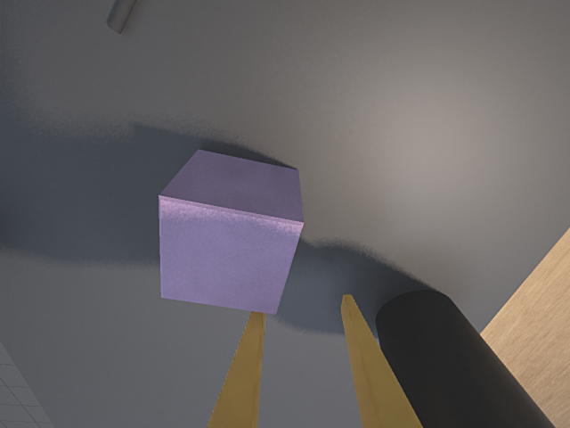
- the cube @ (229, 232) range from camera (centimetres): 9
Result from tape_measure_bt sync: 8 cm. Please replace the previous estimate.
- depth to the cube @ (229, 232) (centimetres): 8
